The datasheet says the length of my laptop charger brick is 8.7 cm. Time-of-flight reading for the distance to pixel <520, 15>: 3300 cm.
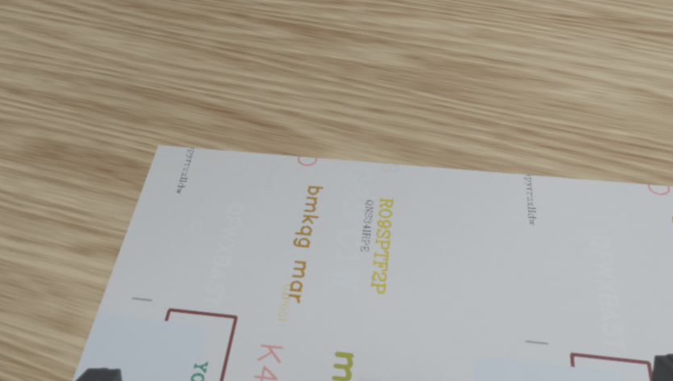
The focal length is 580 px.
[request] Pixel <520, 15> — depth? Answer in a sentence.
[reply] Roughly 27.1 cm. The 3300 cm figure must have the wrong number or unit.
